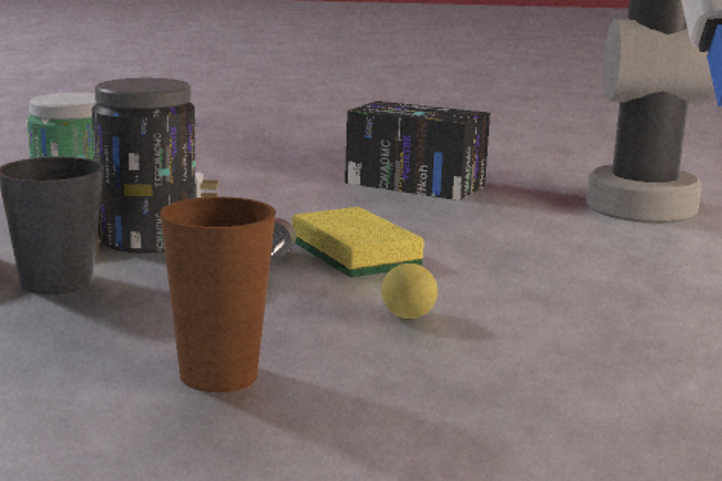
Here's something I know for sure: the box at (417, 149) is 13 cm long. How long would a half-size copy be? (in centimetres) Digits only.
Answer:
6.5
